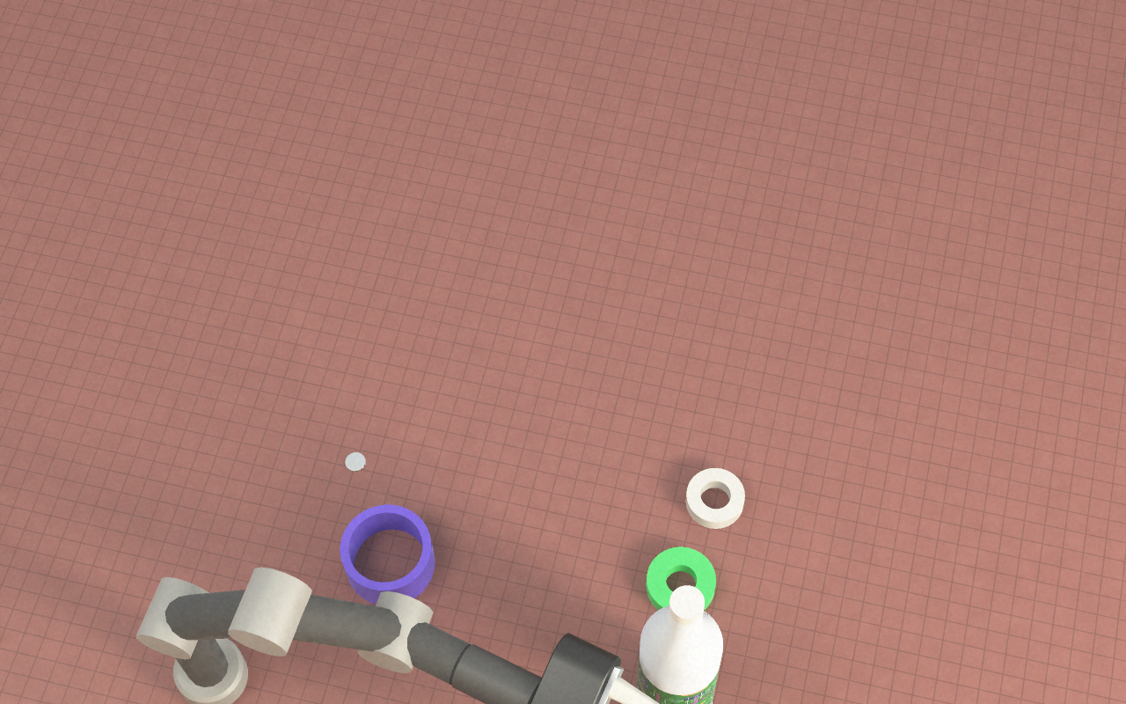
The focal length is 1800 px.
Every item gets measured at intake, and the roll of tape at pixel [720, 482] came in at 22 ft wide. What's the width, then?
About 0.2 ft, going by the photo. Is 22 ft a typo?
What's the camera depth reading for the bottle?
5.3 ft
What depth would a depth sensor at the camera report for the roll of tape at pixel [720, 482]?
6.3 ft
